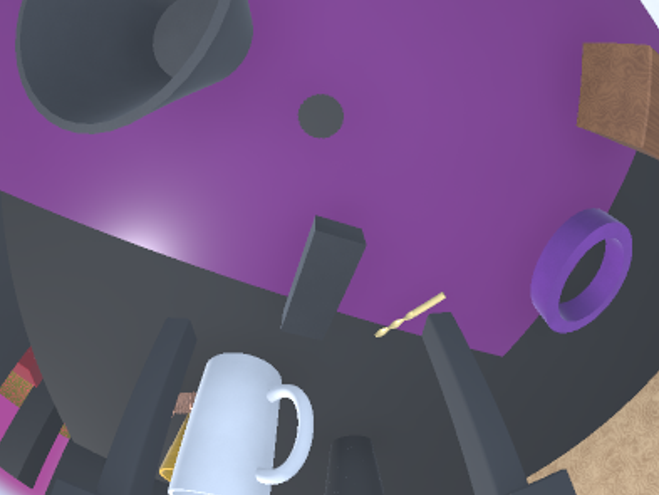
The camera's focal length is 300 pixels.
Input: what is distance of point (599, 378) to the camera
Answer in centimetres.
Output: Approx. 29.4 cm
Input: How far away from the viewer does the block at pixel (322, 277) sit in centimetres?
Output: Approx. 16.3 cm
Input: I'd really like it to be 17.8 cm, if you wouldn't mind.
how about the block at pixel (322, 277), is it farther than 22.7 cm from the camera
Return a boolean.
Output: False
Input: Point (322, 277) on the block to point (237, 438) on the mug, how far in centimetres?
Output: Approx. 11.5 cm
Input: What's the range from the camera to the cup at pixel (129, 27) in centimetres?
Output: Approx. 9.1 cm
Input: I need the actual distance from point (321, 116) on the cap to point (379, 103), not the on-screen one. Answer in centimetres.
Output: Approx. 4.2 cm
